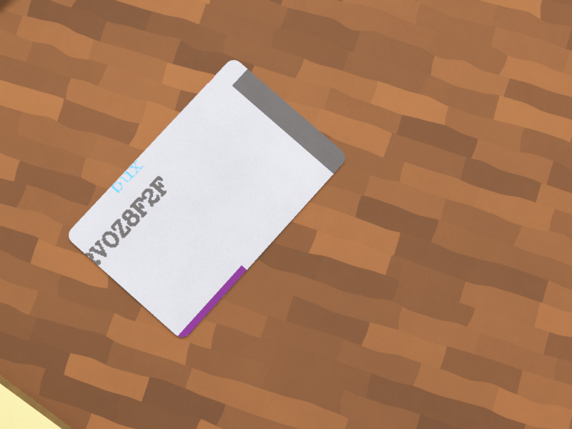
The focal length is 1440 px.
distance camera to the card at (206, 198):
49.5 centimeters
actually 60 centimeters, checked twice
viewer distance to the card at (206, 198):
60 centimeters
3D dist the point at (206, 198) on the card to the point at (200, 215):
0.8 centimeters
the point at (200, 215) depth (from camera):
59.8 centimeters
